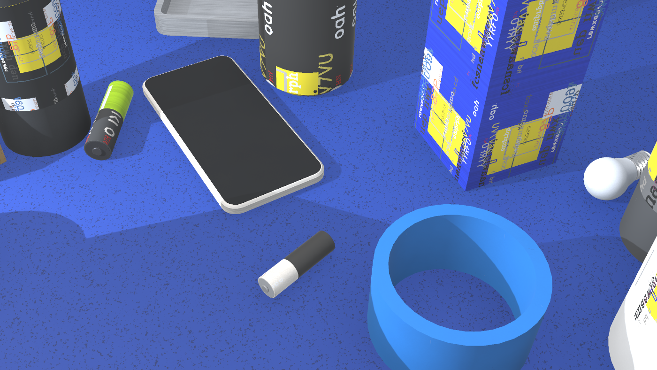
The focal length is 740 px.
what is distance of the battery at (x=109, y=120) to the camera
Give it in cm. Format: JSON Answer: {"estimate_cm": 50.4}
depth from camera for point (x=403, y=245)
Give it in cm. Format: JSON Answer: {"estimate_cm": 41.1}
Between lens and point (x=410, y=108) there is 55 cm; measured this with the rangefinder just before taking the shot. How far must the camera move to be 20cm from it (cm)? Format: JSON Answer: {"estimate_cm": 35}
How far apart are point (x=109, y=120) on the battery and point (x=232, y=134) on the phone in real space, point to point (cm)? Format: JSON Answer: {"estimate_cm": 8.4}
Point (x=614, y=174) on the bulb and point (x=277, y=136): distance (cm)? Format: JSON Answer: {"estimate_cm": 22.1}
